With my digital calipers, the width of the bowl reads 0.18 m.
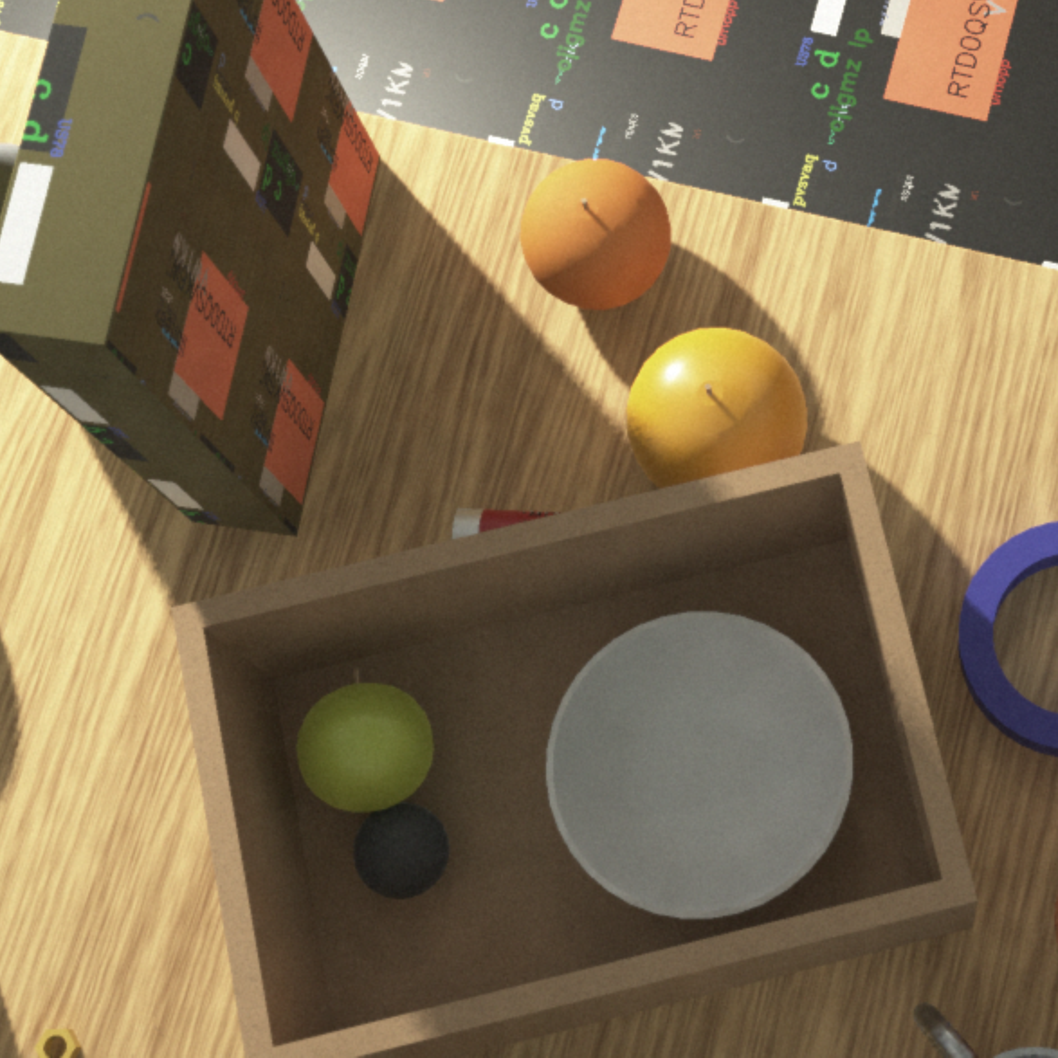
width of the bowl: 0.18 m
